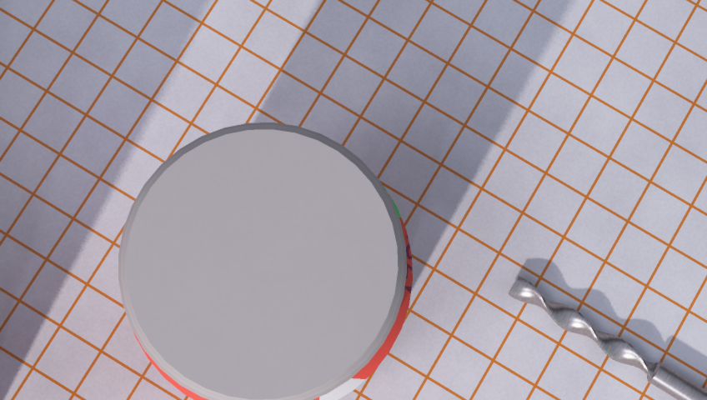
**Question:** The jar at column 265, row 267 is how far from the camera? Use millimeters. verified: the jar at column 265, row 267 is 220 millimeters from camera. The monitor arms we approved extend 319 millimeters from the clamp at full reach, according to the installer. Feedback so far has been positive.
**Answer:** 220 millimeters.

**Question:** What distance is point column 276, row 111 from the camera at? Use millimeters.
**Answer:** 329 millimeters.

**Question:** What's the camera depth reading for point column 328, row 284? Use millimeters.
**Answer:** 220 millimeters.

